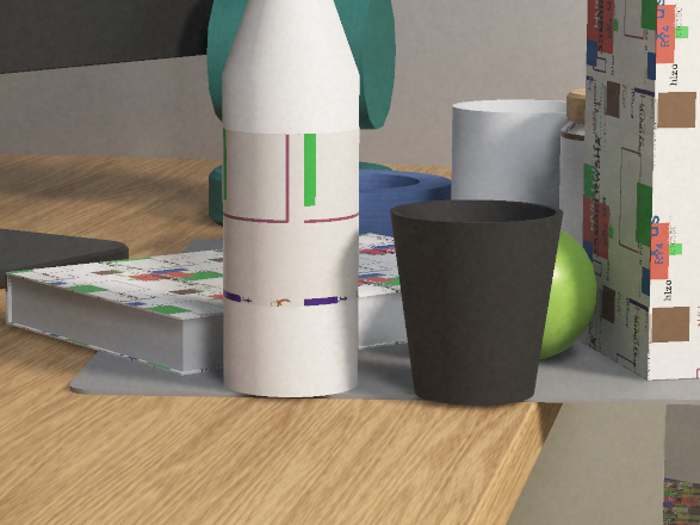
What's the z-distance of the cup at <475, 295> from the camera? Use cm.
101.3 centimeters
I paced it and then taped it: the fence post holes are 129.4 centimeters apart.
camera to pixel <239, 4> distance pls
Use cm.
155.5 centimeters
